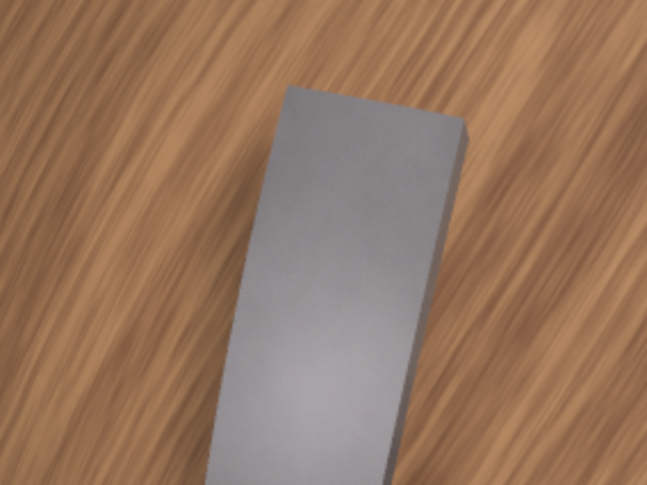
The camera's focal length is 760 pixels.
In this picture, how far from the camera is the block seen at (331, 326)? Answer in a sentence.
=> The camera is 21.7 cm from the block seen at (331, 326).
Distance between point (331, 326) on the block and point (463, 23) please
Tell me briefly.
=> Roughly 11 cm in a straight line.
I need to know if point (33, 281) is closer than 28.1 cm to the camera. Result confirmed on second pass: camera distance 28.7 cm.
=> No
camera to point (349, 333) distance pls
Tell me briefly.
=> 22.4 cm.
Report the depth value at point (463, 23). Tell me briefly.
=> 25.3 cm.
